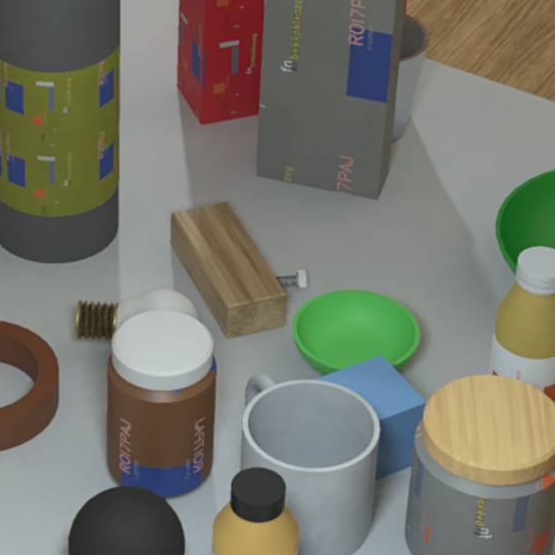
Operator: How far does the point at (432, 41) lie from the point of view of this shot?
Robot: Roughly 3.13 m.
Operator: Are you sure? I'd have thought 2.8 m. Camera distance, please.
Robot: Roughly 3.13 m.
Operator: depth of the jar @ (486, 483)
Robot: Roughly 1.31 m.
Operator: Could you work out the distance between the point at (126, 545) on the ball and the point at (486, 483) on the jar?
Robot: Roughly 0.2 m.
